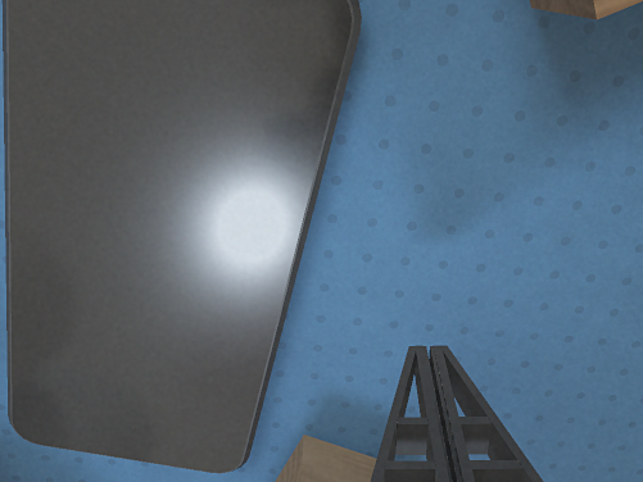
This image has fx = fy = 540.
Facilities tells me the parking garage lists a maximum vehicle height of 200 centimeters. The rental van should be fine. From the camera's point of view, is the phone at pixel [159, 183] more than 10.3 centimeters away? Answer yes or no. Yes.
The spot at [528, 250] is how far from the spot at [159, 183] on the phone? Approx. 9.1 centimeters.
